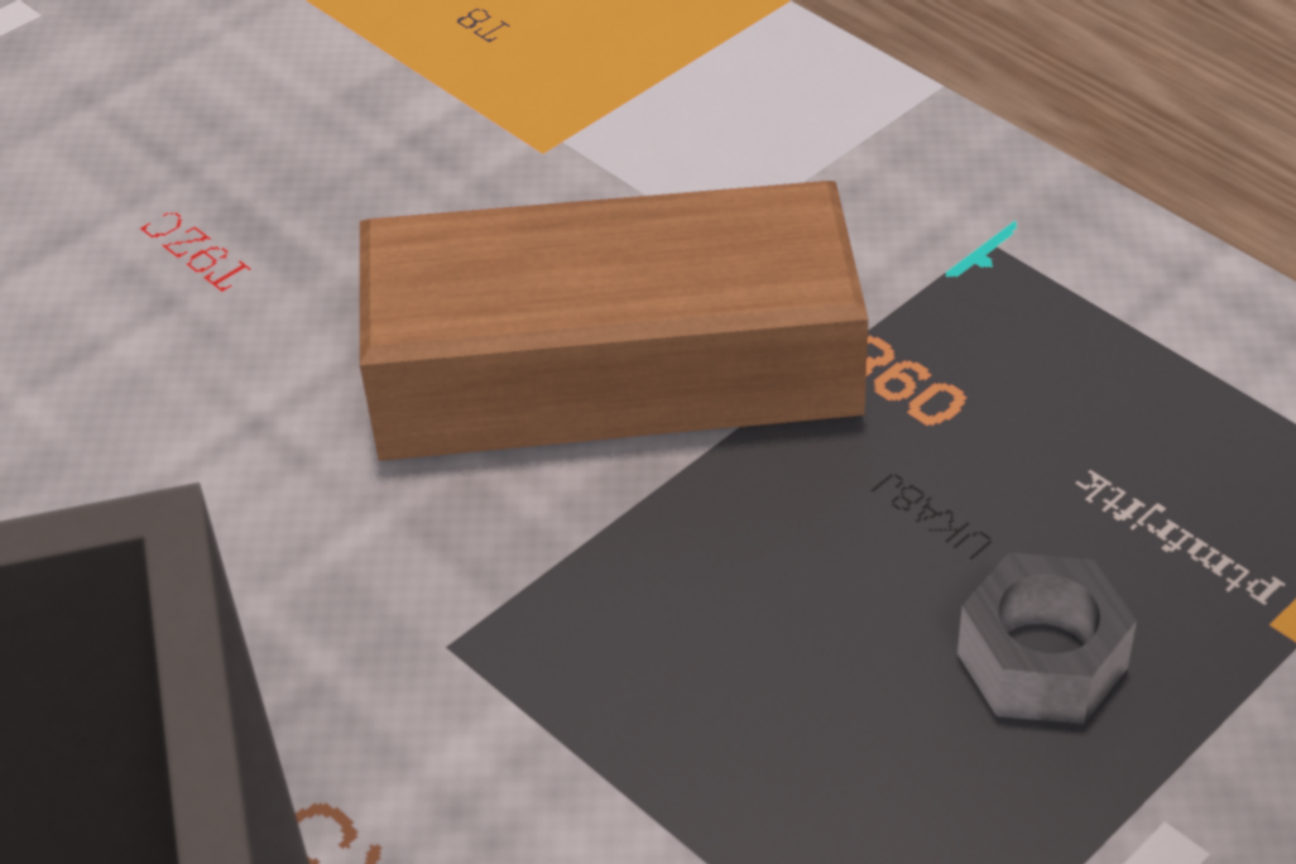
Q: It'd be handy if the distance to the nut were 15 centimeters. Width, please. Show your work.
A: Depth ~ 22.8 cm
Opposite edges: (960, 630), (1130, 645)
Size in pixels = sqrt((1130 - 960)**2 + (645 - 630)**2) = 171 px
Focal length ~ 2160 px
Physical size = depth * size in pixels / focal length = 22.8 * 171 / 2160 = 1.8 cm
